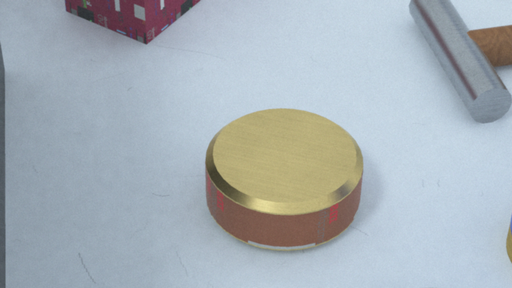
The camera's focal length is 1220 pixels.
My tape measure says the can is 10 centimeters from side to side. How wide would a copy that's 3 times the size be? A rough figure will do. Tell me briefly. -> It works out to 30 centimeters.
